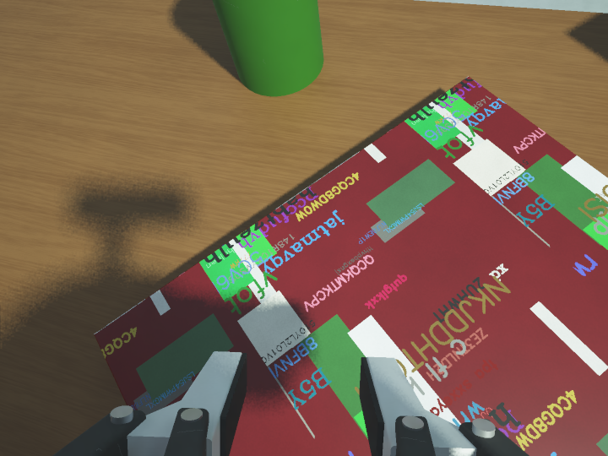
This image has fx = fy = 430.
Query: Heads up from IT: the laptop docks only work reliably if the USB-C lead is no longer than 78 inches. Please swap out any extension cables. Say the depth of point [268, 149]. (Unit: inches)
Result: Approx. 11 inches.
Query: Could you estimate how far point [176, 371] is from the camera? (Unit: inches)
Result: Approx. 8 inches.
